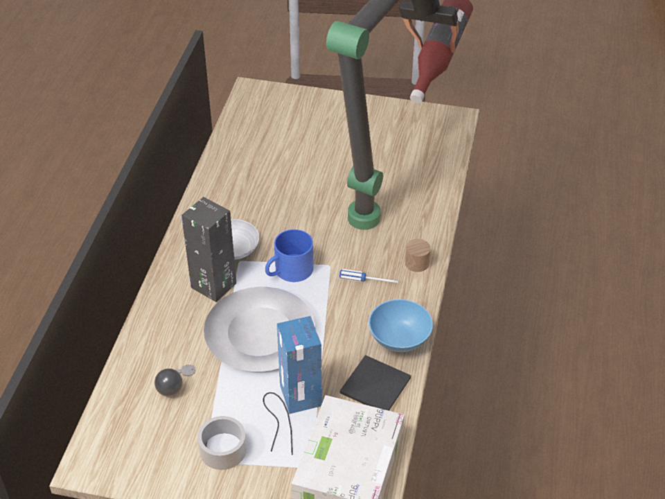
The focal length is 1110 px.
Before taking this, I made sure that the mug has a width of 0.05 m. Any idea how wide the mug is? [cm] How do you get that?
Physical size = 5.0 cm (as stated)
Answer: 5.0 cm
